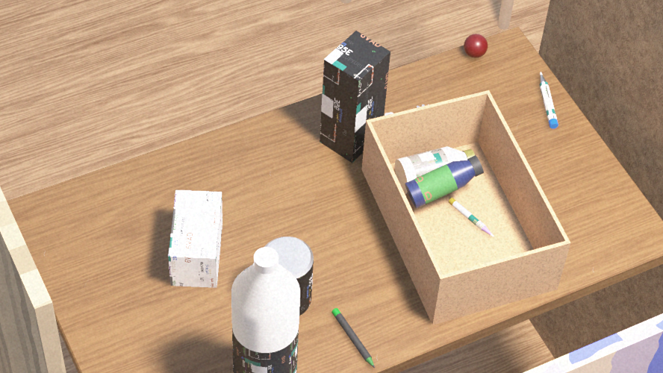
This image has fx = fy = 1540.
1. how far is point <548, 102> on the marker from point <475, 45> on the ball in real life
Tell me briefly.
Looks like 0.15 m.
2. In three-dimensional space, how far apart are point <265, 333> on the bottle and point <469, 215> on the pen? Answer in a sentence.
I get 0.49 m.
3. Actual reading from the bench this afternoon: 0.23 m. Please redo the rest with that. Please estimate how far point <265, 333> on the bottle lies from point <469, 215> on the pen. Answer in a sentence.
I get 0.23 m.
